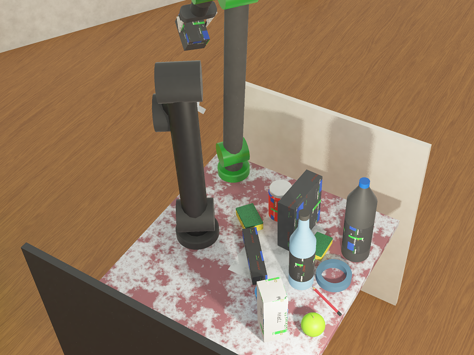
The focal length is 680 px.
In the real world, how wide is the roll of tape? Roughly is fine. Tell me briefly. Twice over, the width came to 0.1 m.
It's 0.1 m.
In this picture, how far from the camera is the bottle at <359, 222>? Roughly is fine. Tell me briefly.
The camera is 1.9 m from the bottle at <359, 222>.
